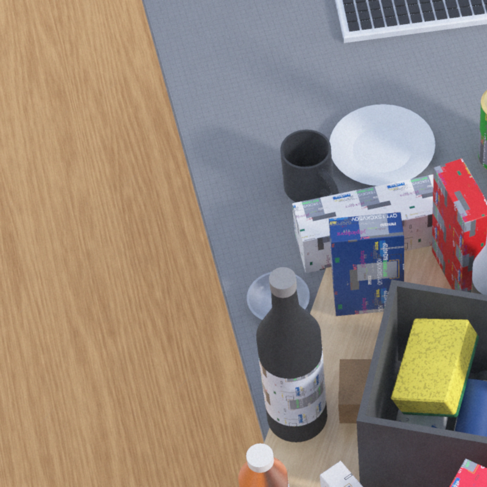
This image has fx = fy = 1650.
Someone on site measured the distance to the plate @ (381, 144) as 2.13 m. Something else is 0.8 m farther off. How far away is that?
2.93 m
